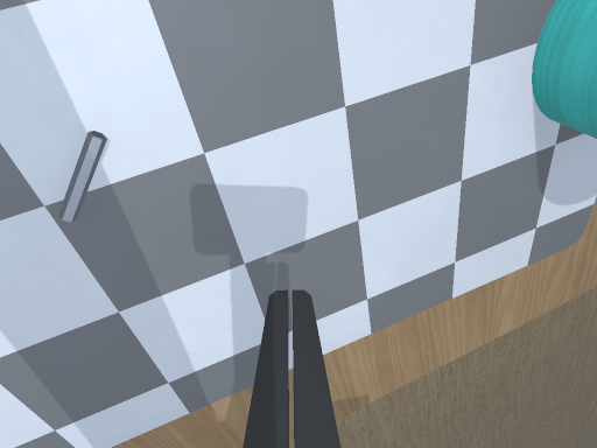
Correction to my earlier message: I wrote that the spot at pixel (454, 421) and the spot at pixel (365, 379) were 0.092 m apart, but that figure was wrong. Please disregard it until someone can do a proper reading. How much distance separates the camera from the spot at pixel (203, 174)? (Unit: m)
0.155
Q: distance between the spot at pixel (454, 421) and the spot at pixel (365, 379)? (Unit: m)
2.251
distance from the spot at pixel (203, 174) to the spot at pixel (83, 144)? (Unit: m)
0.041
